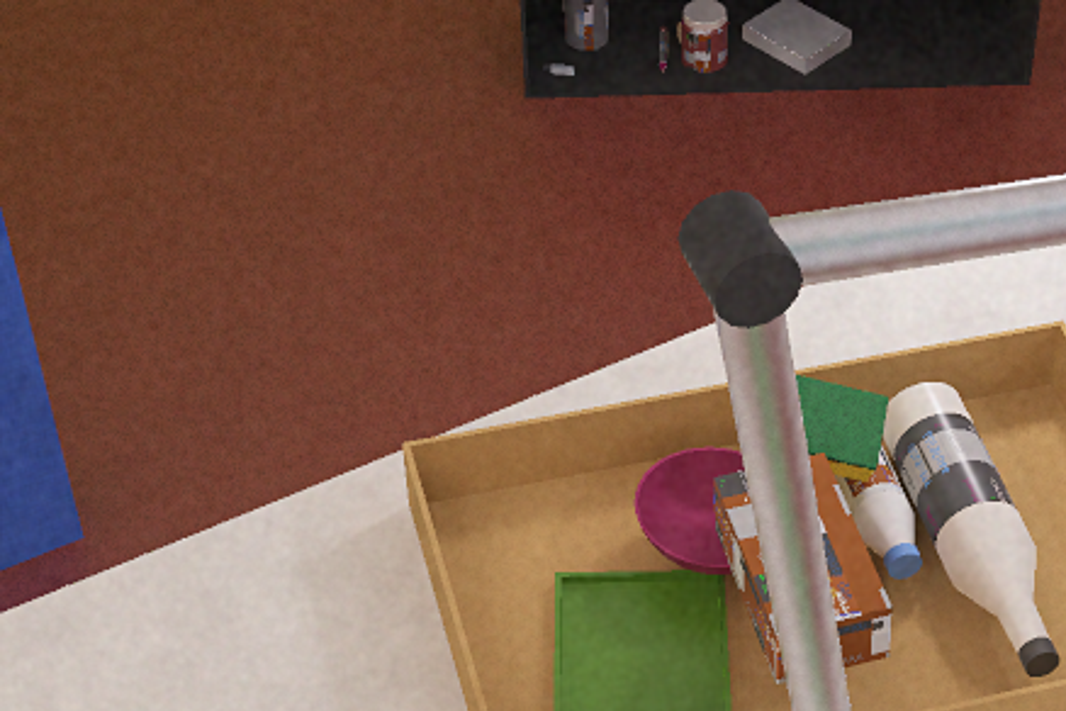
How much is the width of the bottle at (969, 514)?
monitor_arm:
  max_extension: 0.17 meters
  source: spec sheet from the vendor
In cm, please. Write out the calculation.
Depth ≈ 209.1 cm
Opposite edges: (937, 551), (1015, 512)
Size in the image = √((1015 - 937)² + (551 - 512)²) = 87 px
Focal length ≈ 2510 px
True size = depth · size in the image / focal length = 209.1 · 87 / 2510 = 7.2 cm
